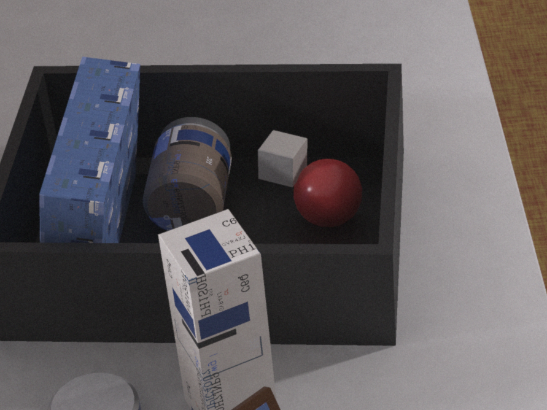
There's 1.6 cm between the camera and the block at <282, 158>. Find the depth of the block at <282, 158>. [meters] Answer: 1.6 cm can't be right. It looks like about 1.6m.
